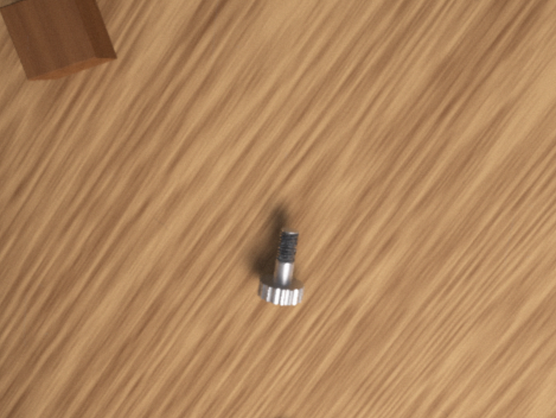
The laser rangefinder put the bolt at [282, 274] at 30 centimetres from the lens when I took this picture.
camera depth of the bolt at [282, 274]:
30 centimetres
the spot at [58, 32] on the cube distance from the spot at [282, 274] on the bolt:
14 centimetres
